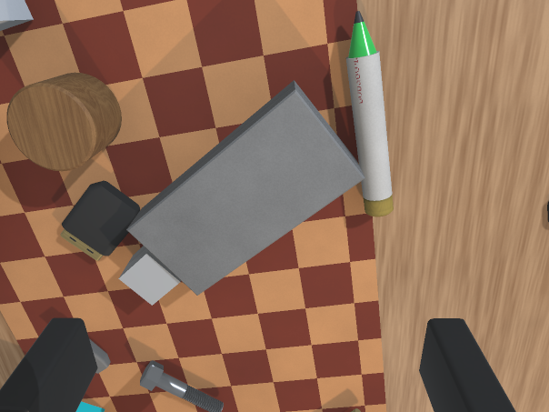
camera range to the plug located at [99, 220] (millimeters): 232
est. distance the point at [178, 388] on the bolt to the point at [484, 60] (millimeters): 270
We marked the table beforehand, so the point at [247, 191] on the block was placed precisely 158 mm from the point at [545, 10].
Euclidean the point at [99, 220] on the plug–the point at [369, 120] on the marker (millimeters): 154
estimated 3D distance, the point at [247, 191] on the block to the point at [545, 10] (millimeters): 158
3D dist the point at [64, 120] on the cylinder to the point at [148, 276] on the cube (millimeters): 93
